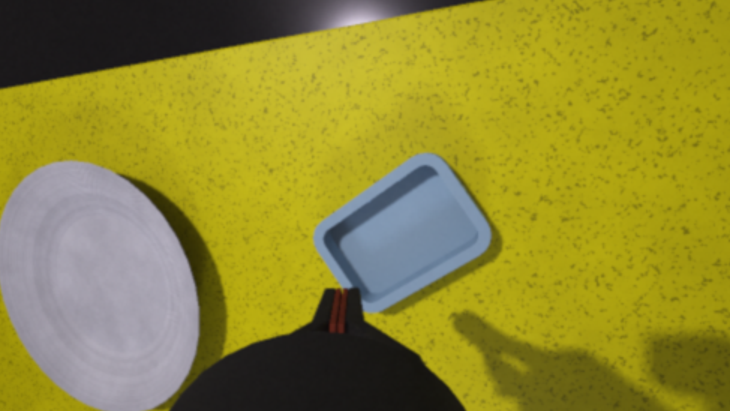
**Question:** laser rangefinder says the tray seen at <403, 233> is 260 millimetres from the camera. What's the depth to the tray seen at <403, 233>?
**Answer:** 260 millimetres

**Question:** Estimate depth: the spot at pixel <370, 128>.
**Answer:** 256 millimetres

